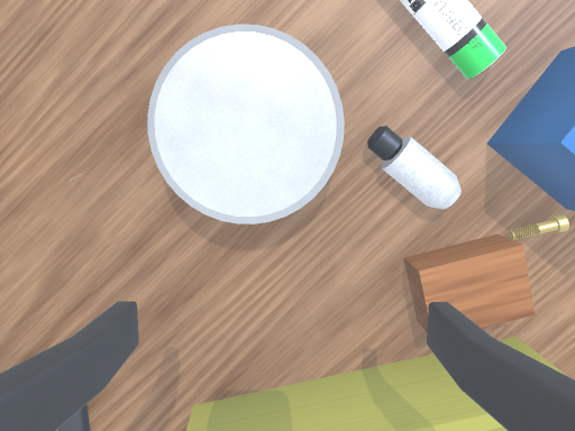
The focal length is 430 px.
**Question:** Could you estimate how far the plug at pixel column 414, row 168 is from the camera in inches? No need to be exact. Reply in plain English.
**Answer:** 8 inches, roughly.

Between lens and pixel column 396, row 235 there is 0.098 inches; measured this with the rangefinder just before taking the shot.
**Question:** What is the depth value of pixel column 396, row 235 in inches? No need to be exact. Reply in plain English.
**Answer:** It looks closer to 9 inches, so I'd double-check that 0.098 inches.

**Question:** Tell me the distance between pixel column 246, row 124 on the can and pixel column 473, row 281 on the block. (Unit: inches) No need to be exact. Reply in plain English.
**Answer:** Straight line: 5 inches.

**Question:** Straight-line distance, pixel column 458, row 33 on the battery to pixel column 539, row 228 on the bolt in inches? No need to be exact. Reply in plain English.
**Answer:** Around 4 inches.

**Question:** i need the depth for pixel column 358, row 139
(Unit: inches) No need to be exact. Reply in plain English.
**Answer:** It's 9 inches away.

